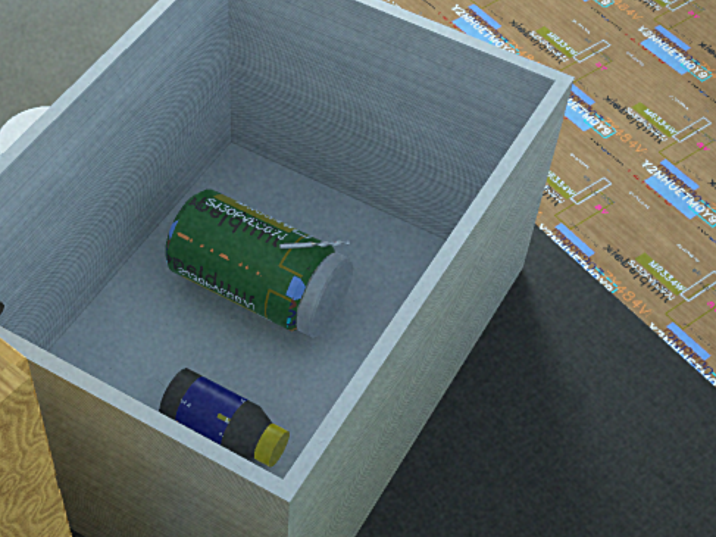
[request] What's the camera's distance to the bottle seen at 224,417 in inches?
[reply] Around 36.7 inches.
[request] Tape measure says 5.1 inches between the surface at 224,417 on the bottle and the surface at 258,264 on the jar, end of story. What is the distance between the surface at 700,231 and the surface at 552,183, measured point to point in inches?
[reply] Around 10.3 inches.
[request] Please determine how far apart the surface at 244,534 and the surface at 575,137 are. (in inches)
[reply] Around 65.7 inches.
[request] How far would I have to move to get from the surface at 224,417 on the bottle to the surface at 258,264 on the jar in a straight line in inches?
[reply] 5.1 inches.
